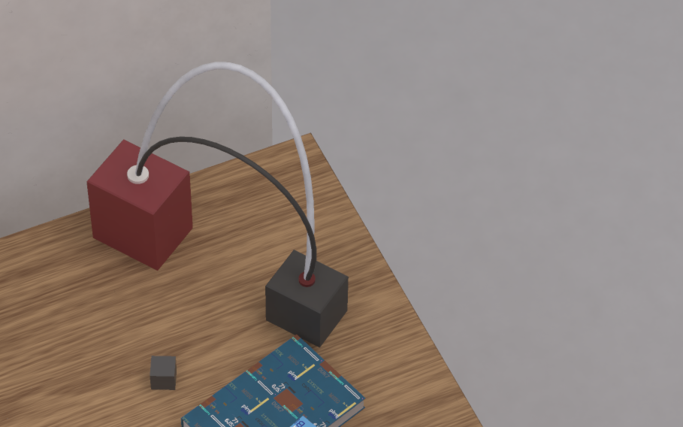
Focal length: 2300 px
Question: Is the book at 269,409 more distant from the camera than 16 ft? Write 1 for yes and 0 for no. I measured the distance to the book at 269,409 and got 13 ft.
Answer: 0

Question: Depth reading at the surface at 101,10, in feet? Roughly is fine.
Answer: 14 ft

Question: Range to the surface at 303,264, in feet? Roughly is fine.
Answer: 13 ft

